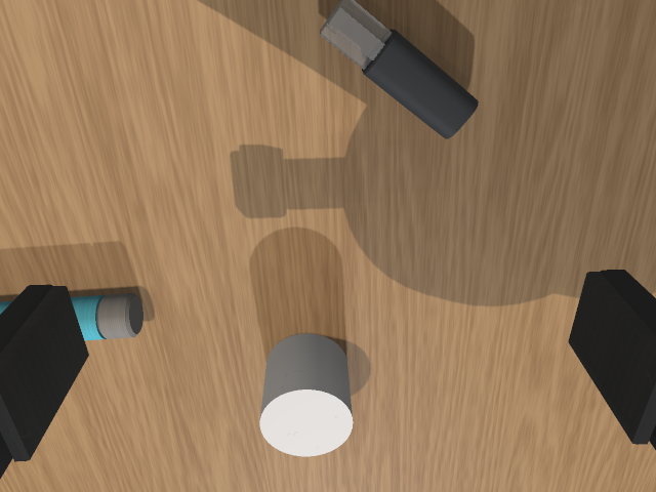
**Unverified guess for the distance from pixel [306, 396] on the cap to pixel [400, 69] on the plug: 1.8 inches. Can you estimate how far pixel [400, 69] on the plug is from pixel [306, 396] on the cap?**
4 inches

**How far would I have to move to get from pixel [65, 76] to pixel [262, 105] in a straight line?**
2.2 inches

